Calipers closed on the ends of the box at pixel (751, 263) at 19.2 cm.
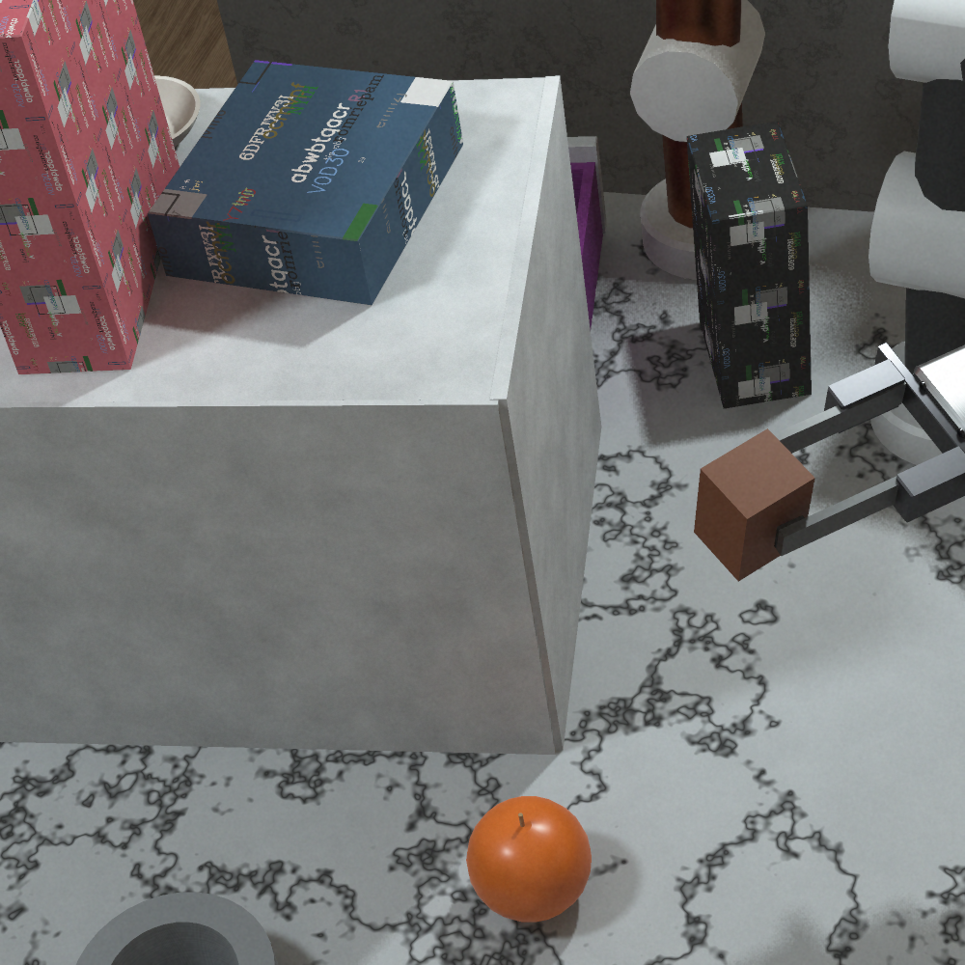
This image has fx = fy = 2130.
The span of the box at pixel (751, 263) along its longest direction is 19.2 cm.
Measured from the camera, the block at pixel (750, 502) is 103.5 cm away.
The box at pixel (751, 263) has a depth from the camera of 140.5 cm.
